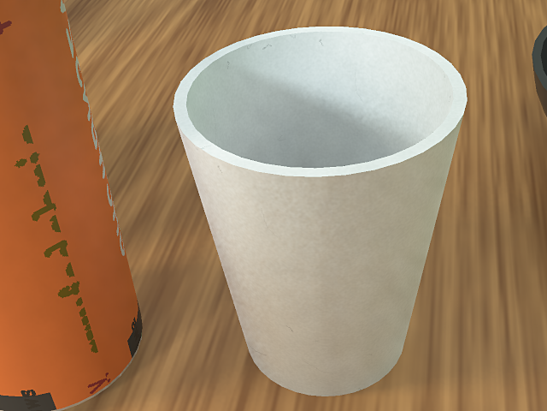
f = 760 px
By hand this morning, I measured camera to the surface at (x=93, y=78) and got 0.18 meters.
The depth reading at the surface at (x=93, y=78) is 0.18 meters.
